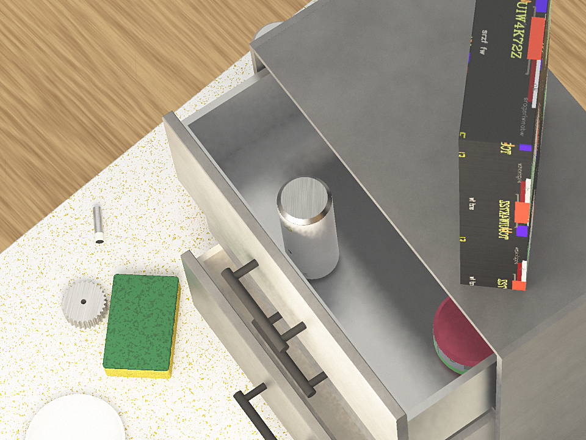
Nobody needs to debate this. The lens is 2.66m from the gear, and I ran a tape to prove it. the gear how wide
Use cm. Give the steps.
Depth = 266.0 cm, as given
Edges: (63, 313), (106, 296)
Size in pixels = sqrt((106 - 63)**2 + (313 - 296)**2) = 46 px
Focal length ~ 2310 px
Real size = depth * size in pixels / focal length = 266.0 * 46 / 2310 = 5.3 cm
